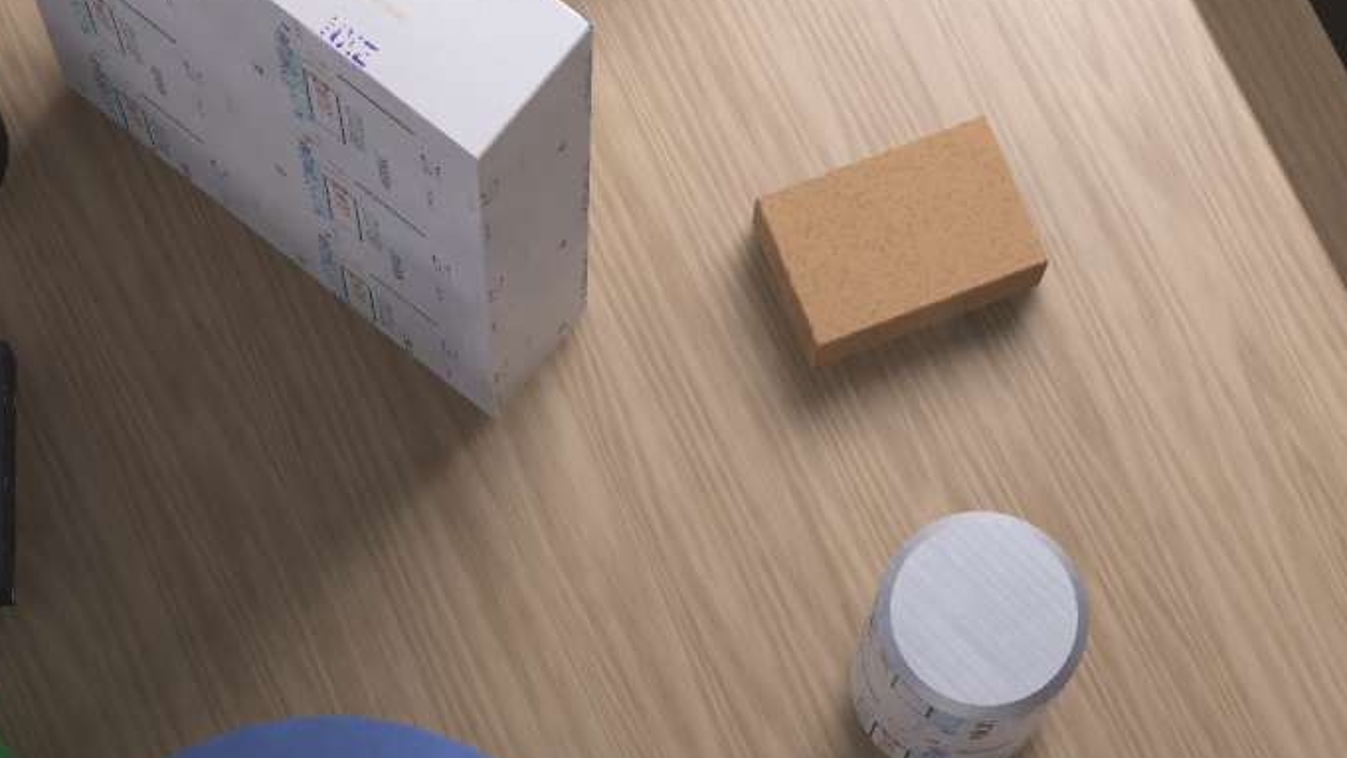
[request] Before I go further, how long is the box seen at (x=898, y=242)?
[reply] 0.09 m
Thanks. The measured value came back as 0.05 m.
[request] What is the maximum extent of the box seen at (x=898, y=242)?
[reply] 0.05 m
